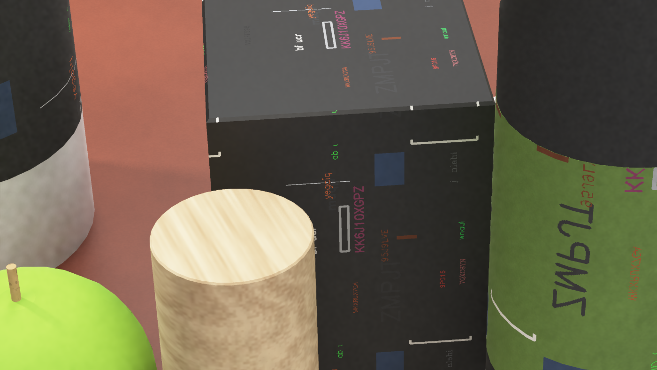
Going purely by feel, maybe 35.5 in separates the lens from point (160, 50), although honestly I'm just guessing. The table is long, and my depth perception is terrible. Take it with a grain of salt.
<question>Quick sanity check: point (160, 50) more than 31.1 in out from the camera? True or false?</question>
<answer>false</answer>
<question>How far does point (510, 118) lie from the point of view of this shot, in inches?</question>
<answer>15</answer>
